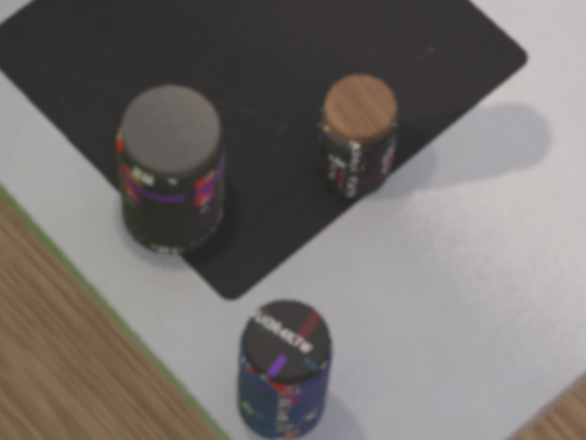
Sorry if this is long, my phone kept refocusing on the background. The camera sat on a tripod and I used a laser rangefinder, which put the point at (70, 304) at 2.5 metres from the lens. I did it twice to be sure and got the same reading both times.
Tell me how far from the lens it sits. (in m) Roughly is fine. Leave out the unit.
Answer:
2.5
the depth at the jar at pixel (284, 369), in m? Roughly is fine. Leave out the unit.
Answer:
1.6
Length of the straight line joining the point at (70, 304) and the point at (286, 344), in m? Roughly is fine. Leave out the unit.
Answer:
0.9
